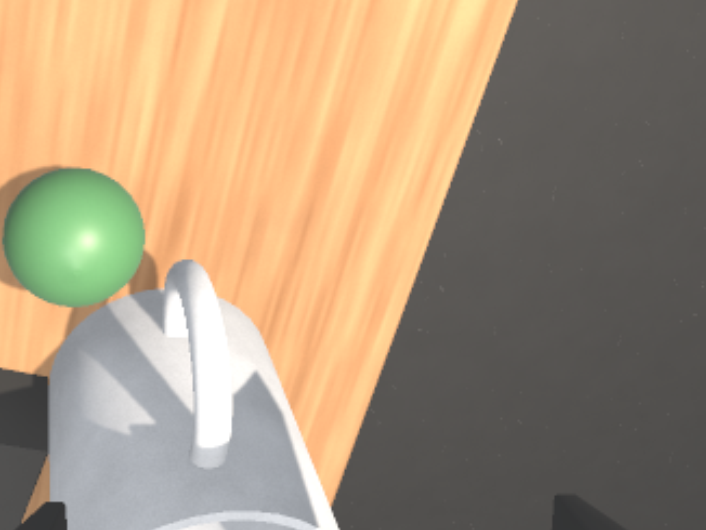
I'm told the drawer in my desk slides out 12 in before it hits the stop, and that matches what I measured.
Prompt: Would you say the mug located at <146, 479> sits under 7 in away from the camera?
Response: No.

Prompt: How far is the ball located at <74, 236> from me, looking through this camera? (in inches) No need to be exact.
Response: 9 in.

